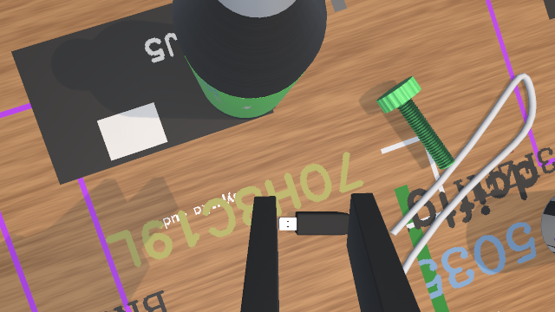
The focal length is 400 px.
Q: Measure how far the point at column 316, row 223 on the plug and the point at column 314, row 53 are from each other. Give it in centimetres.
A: 14.4 centimetres
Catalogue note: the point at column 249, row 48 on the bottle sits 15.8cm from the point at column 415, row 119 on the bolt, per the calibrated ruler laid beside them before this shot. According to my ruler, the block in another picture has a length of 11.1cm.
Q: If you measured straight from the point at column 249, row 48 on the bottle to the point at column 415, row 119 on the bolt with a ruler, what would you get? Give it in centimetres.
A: 15.8 centimetres
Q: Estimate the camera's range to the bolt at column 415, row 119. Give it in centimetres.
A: 24.7 centimetres
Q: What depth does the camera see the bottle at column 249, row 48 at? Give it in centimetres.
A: 12.1 centimetres
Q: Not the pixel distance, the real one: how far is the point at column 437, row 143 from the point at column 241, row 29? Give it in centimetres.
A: 17.5 centimetres
